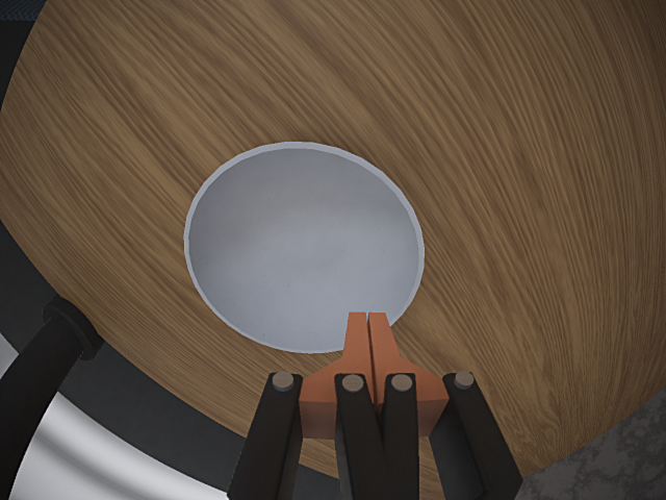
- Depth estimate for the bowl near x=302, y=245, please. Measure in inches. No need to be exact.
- About 8 inches.
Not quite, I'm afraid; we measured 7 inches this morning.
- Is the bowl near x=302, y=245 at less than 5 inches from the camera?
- No.
